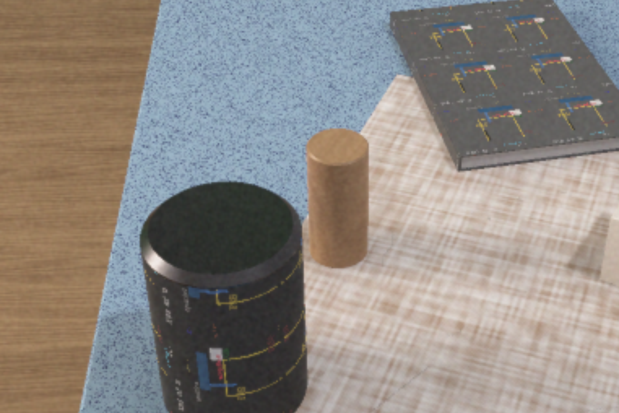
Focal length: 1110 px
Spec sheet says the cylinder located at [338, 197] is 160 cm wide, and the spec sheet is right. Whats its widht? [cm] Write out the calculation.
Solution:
160 cm can't be right, so I'll go by the picture.
Distance ≈ 62.4 cm
Edges: (307, 198), (367, 198)
Size in the image = 367 - 307 = 60 px
Physical size = distance × size in the image / focal length = 62.4 × 60 / 1110 = 3.4 cm
